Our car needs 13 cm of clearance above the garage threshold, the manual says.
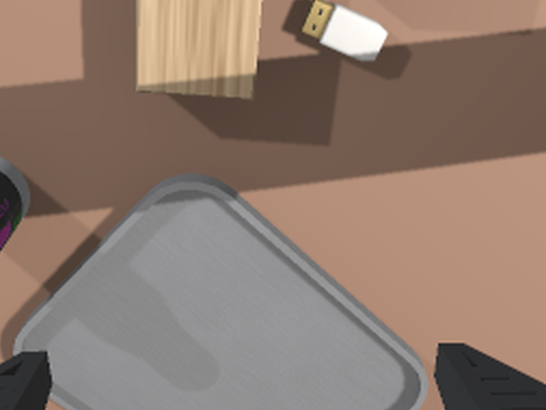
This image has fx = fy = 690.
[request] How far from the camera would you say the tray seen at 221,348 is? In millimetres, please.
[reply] 422 millimetres
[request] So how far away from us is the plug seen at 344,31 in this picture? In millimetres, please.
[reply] 340 millimetres
